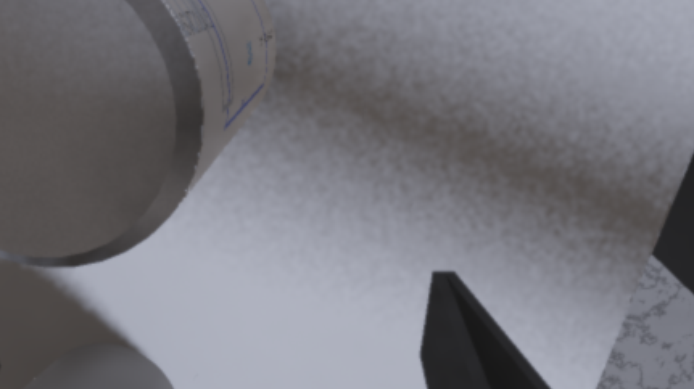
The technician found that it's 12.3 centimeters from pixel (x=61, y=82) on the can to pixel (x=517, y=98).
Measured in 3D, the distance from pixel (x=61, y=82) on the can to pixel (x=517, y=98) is 12.3 centimeters.
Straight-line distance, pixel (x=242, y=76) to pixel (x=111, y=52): 3.8 centimeters.
